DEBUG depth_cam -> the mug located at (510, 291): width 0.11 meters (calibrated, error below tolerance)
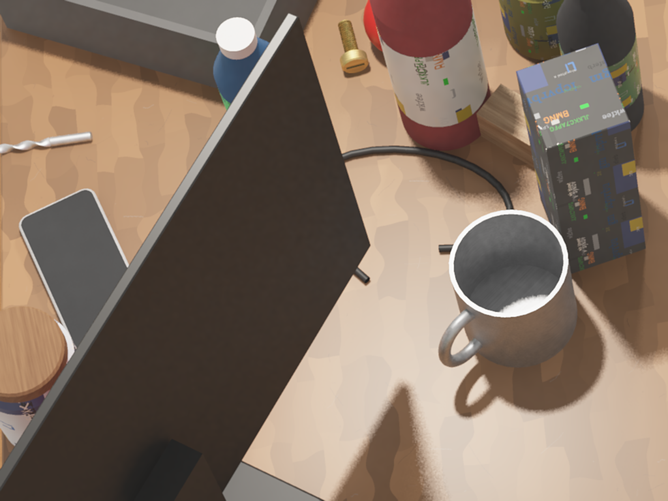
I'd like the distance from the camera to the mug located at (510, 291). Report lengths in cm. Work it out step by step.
True size ≈ 11.0 cm, as given
Endpoints: (453, 288), (573, 289)
Apparent size = sqrt((573 - 453)^2 + (289 - 288)^2) = 120 px
Focal length ≈ 2870 px
Distance = focal length * true size / apparent size = 2870 * 11.0 / 120 = 263.1 cm
